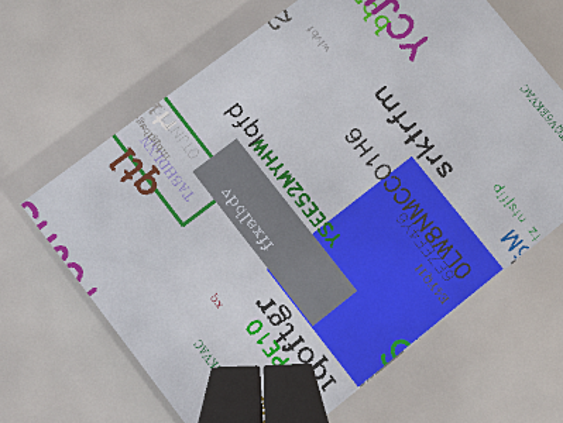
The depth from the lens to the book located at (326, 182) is 18.3 cm.
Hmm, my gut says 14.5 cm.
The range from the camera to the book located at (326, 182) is 18.3 cm.
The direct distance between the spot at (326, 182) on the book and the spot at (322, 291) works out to 4.4 cm.
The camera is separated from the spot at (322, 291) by 17.5 cm.
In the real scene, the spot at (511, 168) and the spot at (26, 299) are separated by 20.9 cm, point to point.
